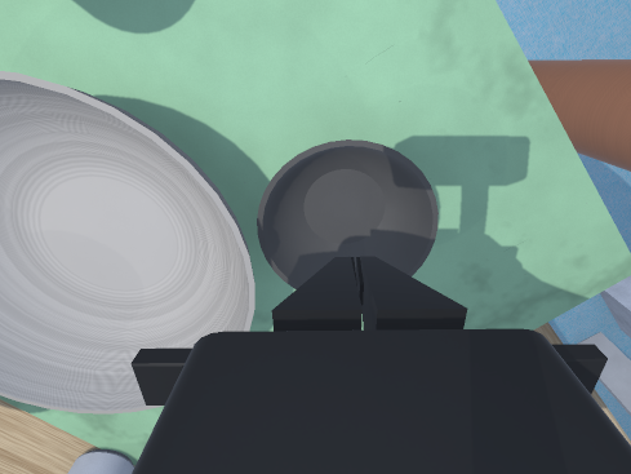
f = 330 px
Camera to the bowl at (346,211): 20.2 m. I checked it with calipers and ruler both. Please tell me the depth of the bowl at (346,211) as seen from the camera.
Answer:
20.2 m can't be right. It looks like about 20.2 centimeters.
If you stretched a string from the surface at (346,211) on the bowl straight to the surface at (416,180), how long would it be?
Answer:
5 centimeters
